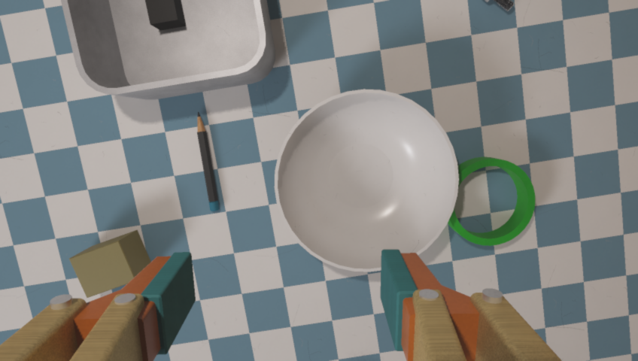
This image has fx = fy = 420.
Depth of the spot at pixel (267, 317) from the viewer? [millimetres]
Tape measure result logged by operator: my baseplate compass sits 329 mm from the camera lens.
I'd estimate 477 mm.
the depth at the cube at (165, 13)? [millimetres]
Roughly 404 mm.
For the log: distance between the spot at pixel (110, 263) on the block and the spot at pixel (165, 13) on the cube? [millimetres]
249 mm or so.
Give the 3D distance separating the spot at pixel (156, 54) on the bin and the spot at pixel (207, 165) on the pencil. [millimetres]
~125 mm
